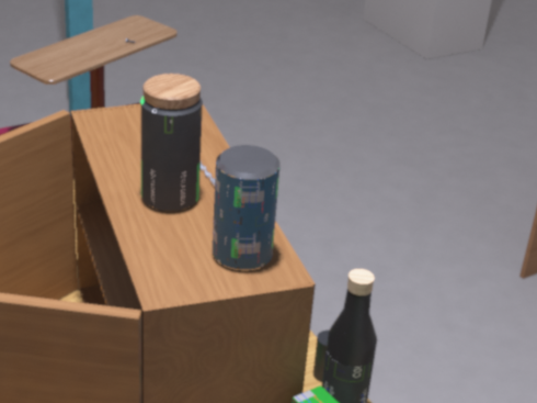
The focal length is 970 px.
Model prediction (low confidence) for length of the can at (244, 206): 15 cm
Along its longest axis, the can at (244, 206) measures 13 cm.
